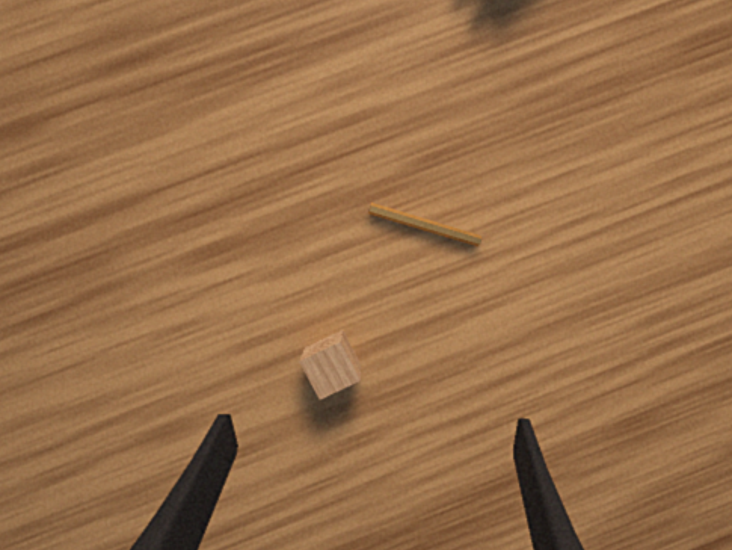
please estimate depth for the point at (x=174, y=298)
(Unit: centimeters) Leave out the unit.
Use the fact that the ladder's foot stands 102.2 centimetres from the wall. 24.2
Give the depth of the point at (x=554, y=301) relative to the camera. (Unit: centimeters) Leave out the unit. 23.9
